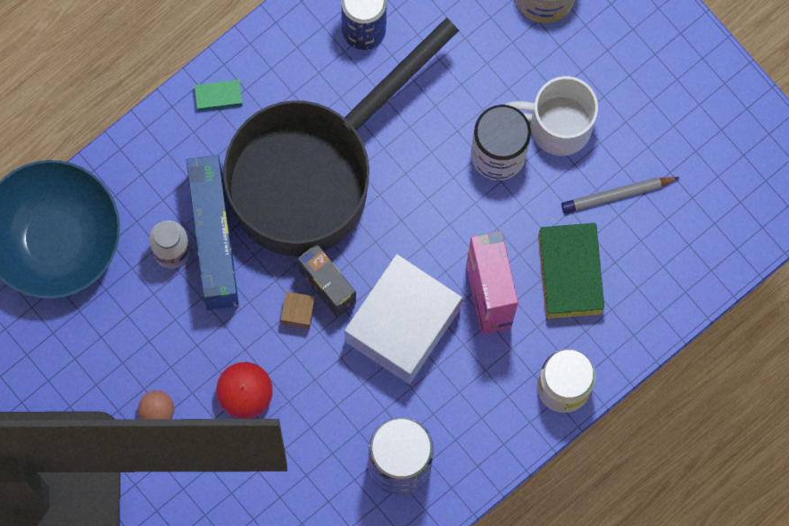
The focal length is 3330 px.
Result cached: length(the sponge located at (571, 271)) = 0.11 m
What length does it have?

0.11 m

